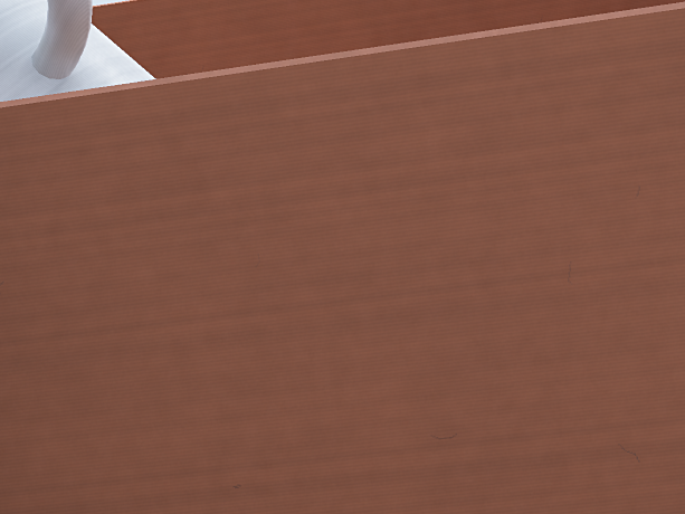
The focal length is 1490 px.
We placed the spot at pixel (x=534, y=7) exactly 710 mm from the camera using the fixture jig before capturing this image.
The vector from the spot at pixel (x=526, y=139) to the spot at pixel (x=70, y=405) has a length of 120 mm.
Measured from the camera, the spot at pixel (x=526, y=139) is 319 mm away.
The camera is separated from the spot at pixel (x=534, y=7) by 710 mm.
